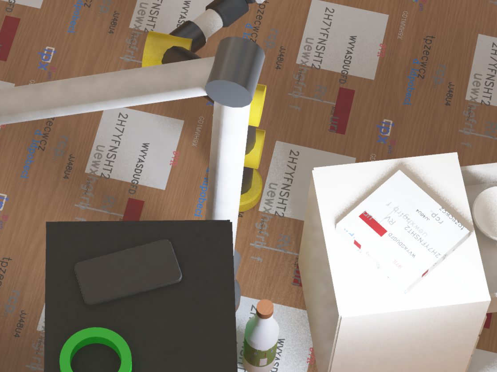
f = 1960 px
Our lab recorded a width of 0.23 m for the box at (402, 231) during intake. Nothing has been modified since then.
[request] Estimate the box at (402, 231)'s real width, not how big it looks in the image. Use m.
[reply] 0.23 m.
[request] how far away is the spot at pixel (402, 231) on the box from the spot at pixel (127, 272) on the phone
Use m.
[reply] 0.76 m.
